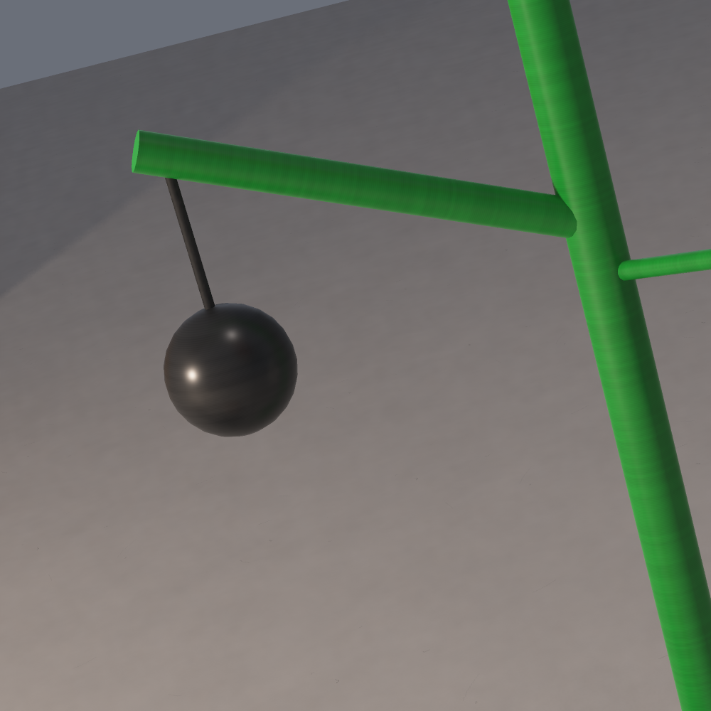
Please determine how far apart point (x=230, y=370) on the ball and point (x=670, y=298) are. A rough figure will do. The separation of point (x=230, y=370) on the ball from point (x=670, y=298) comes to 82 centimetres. 82 centimetres.
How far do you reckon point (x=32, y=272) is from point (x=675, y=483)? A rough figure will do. 145 centimetres.
